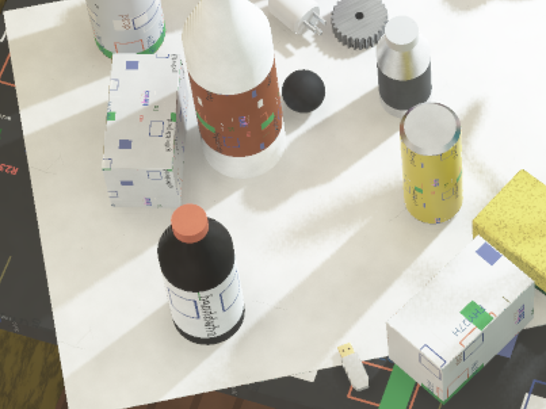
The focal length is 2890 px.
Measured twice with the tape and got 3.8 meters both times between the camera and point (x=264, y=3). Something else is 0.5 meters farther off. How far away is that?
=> 4.3 meters
